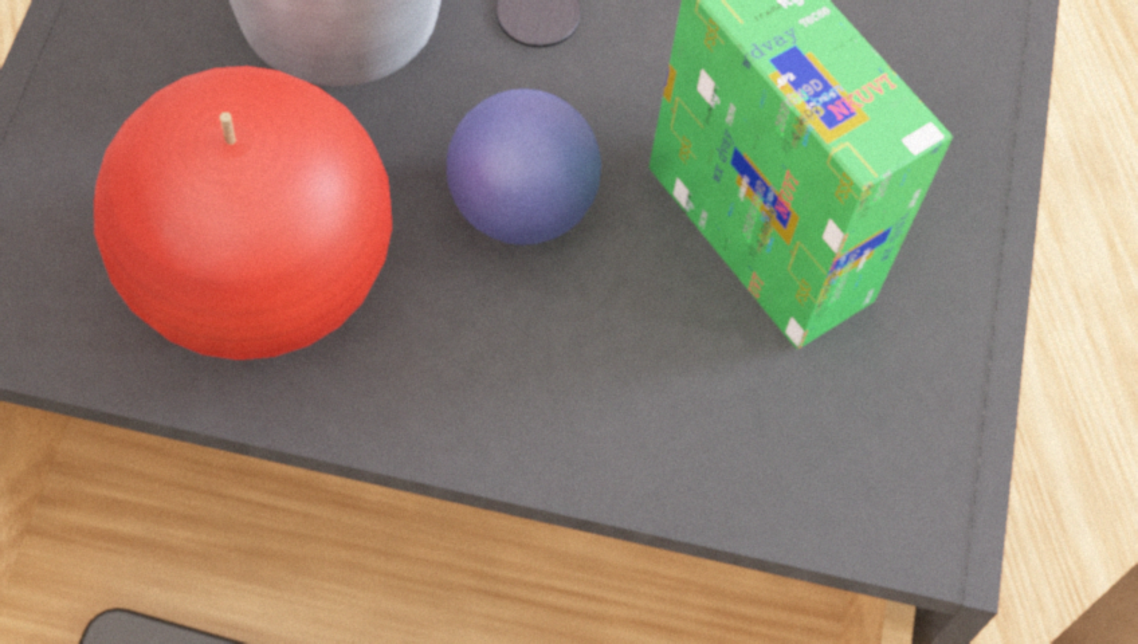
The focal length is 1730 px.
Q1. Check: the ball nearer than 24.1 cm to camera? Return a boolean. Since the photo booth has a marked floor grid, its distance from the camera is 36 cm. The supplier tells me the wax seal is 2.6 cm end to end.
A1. false

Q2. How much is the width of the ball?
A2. 3.3 cm

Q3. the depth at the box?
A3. 33.5 cm from the camera.

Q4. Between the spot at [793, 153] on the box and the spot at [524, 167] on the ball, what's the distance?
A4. Straight line: 5.8 cm.

